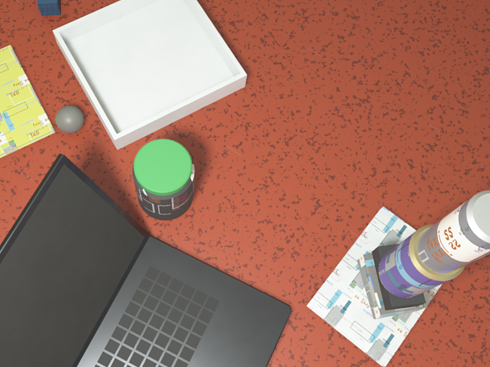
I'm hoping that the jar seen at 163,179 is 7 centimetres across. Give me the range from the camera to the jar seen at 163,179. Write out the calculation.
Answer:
Physical size ≈ 8.0 cm
Edge pixels: (133, 179), (193, 179)
Size in the image = 193 − 133 = 60 px
Focal length ≈ 600 px
Depth = focal length × physical size / size in the image = 600 × 8.0 / 60 = 80.0 cm
